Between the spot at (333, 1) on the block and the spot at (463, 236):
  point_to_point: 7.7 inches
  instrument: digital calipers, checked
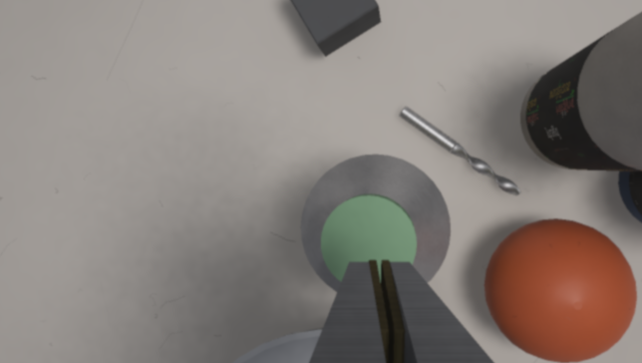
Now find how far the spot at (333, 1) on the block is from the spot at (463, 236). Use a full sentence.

The spot at (333, 1) on the block and the spot at (463, 236) are 7.7 inches apart.

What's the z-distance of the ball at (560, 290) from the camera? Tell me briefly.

The ball at (560, 290) sits 13.8 inches from the camera.

